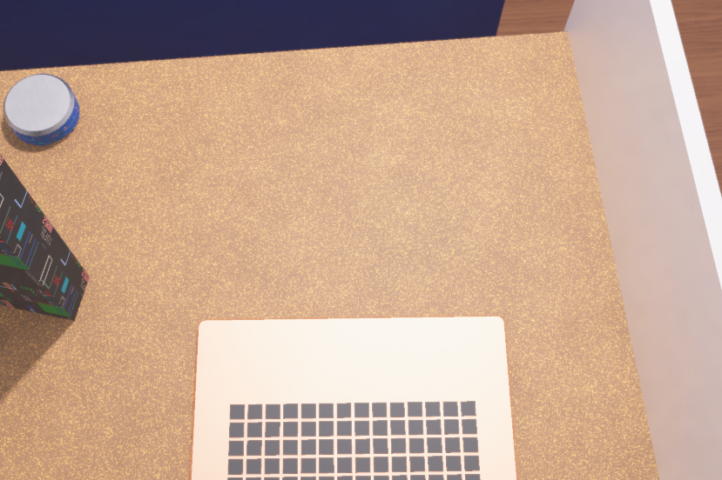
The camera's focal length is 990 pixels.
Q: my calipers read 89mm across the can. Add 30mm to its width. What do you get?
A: 119mm
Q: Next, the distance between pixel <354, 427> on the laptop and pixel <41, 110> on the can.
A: 557mm
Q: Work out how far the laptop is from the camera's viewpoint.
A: 1114mm
